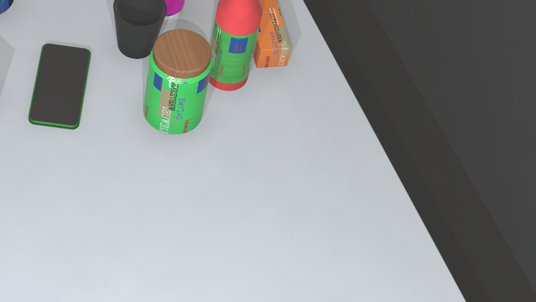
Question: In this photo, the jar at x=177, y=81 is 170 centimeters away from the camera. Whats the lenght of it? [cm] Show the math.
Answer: Distance from the camera = 170.0 cm (from the question)
Opposite edges: (167, 133), (186, 29)
Size in the image = sqrt((186 - 167)^2 + (133 - 29)^2) = 106 px
Focal length ≈ 1290 px
True size = distance from the camera * size in the image / focal length = 170.0 * 106 / 1290 = 14.0 cm
